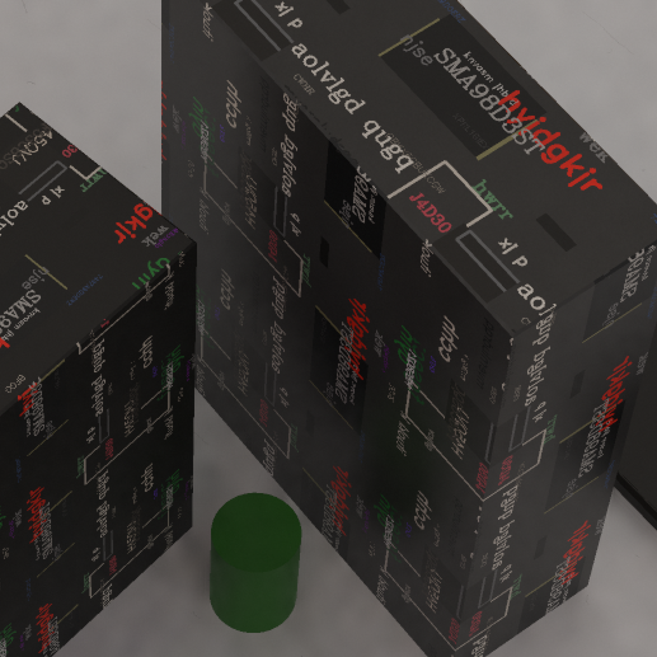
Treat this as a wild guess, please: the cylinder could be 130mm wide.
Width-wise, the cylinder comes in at 27mm.
